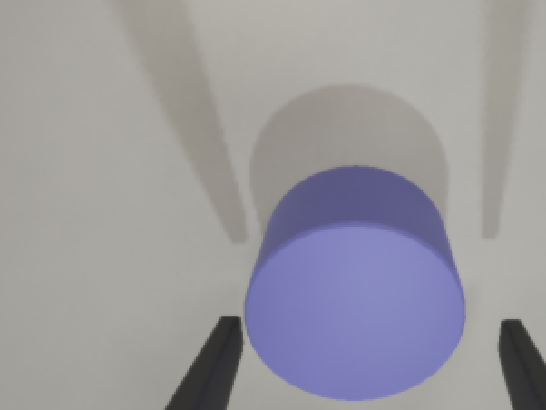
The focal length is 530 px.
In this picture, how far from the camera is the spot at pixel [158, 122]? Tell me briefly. The spot at pixel [158, 122] sits about 14.8 cm away.
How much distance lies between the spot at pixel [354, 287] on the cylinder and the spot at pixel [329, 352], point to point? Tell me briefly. Around 2.1 cm, point to point.
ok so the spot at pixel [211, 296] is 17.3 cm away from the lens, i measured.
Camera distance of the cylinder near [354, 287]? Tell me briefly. The camera is 12.4 cm from the cylinder near [354, 287].
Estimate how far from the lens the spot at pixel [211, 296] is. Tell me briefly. 17.3 cm from the camera.
